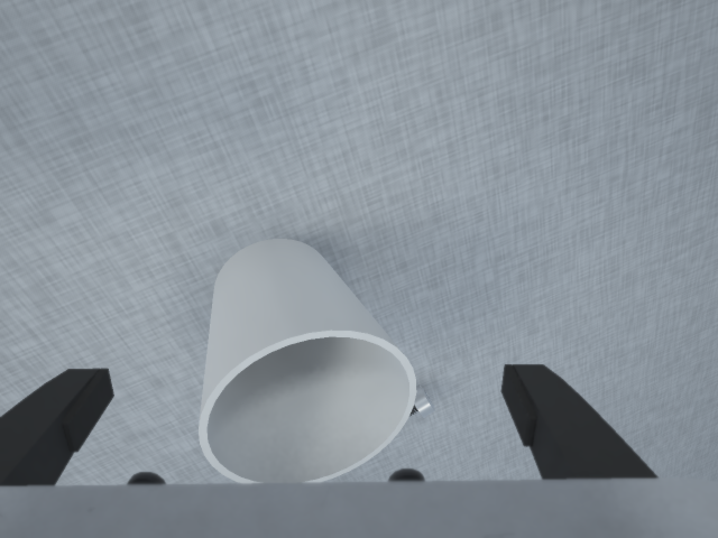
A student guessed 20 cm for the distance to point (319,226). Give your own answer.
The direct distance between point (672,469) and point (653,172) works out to 37 cm.
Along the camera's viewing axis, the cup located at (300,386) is 27 cm out.
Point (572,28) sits 25 cm from the camera.
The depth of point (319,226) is 27 cm.
